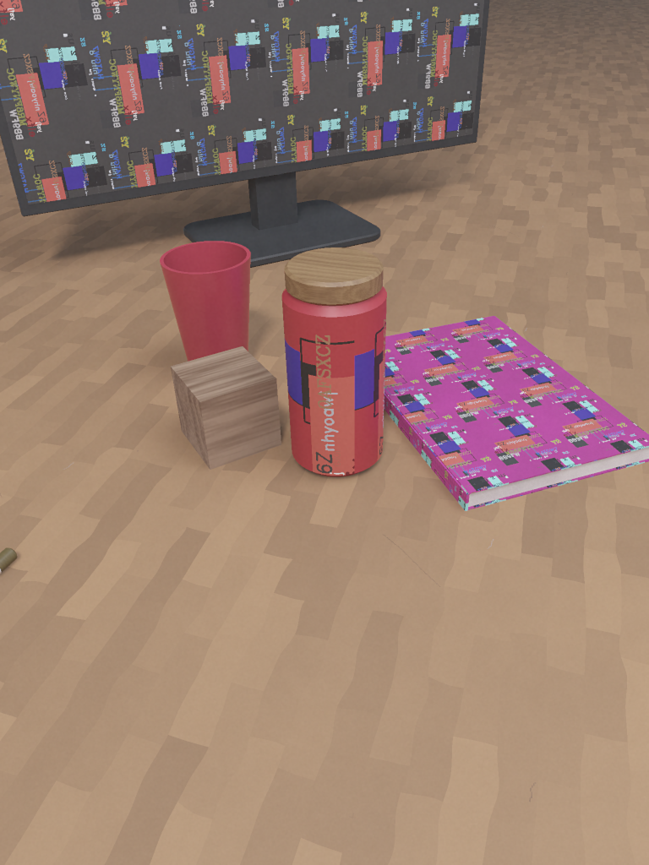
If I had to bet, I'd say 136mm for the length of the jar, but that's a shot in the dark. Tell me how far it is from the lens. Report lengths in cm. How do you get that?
Real span ≈ 15.4 cm
Edge pixels: (334, 247), (334, 476)
Span in the image = 476 - 247 = 229 px
Focal length ≈ 710 px
Distance from the camera = focal length * real span / span in the image = 710 * 15.4 / 229 = 47.7 cm
